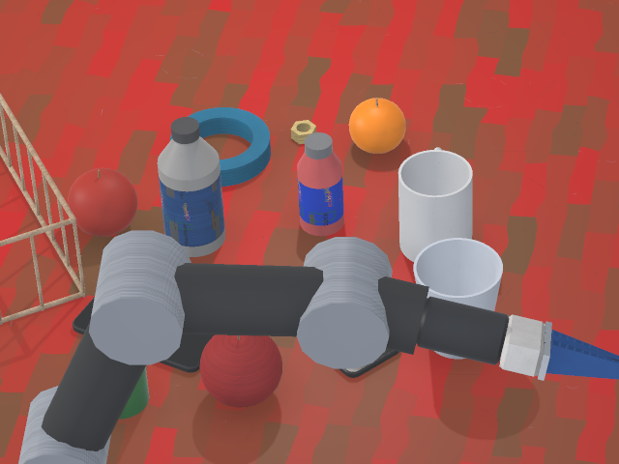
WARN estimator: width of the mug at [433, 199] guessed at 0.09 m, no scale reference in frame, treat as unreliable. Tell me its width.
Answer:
About 0.08 m
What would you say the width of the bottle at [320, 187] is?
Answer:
About 0.05 m
